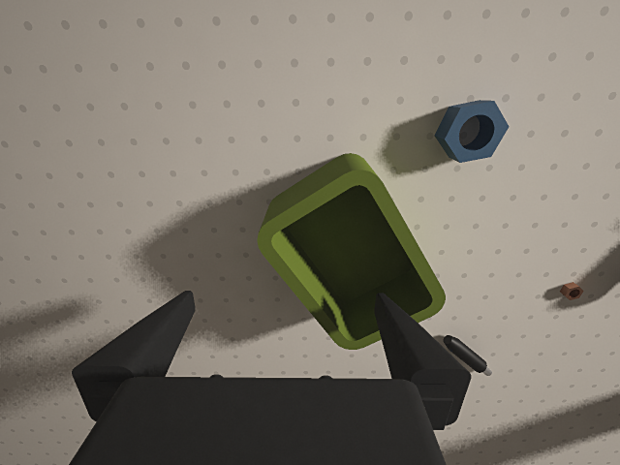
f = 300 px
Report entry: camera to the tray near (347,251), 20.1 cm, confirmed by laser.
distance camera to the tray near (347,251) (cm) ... 20.1
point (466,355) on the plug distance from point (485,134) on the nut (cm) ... 16.3
